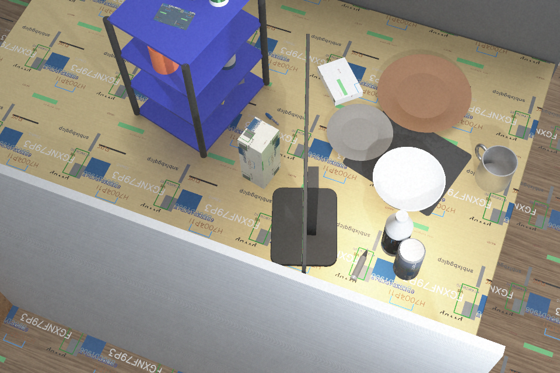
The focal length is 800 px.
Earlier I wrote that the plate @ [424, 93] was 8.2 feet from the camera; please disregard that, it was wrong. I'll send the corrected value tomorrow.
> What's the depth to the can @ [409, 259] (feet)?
The can @ [409, 259] sits 6.3 feet from the camera.
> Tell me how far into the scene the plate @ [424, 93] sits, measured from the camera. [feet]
In camera coordinates, the plate @ [424, 93] has a depth of 7.4 feet.
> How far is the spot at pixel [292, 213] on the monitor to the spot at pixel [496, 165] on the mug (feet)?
A string stretched from the spot at pixel [292, 213] on the monitor to the spot at pixel [496, 165] on the mug would measure 1.9 feet.
